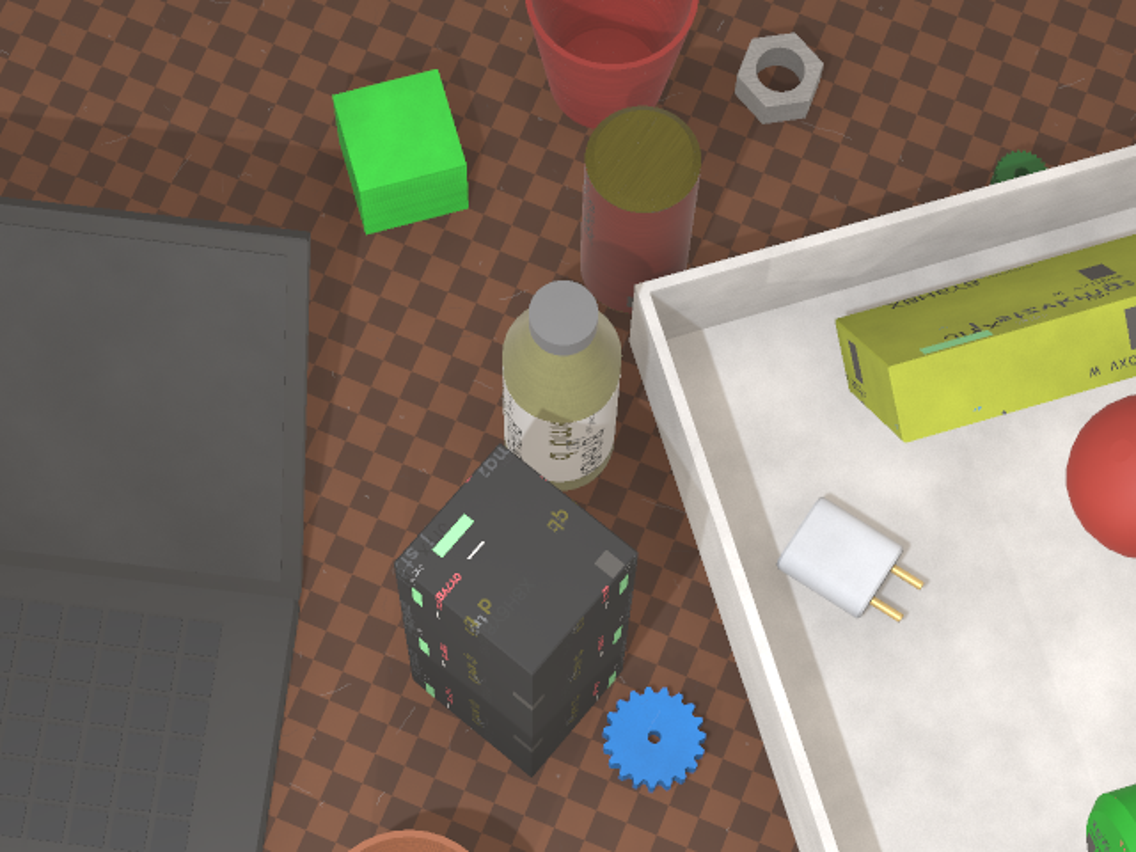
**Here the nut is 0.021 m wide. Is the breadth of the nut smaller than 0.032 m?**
yes

